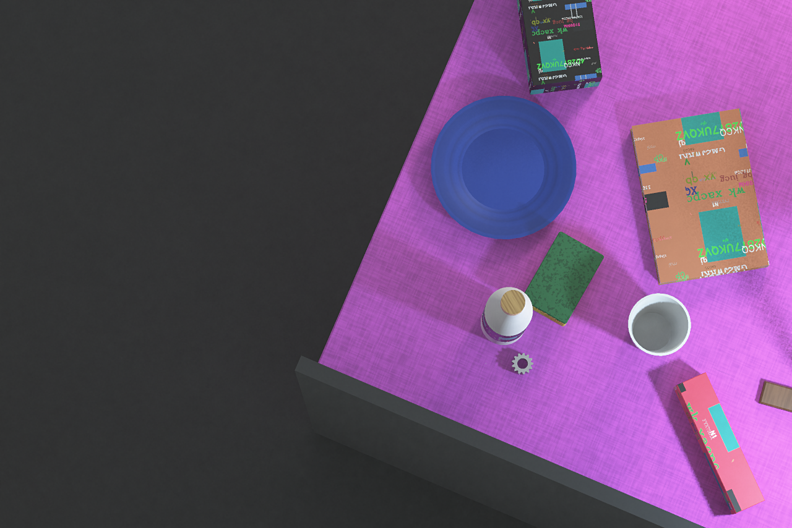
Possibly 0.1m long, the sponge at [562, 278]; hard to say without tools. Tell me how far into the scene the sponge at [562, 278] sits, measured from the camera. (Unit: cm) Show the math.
True size ~ 10.8 cm
Edge pixels: (541, 314), (582, 243)
Size in pixels = sqrt((582 - 541)**2 + (314 - 243)**2) = 82 px
Focal length ~ 2560 px
Depth = focal length * true size / size in pixels = 2560 * 10.8 / 82 = 337.2 cm
